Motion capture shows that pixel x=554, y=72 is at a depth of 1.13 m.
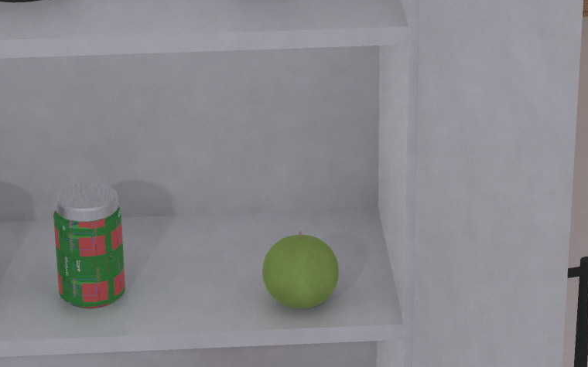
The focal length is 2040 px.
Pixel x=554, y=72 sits 1.13 m from the camera.
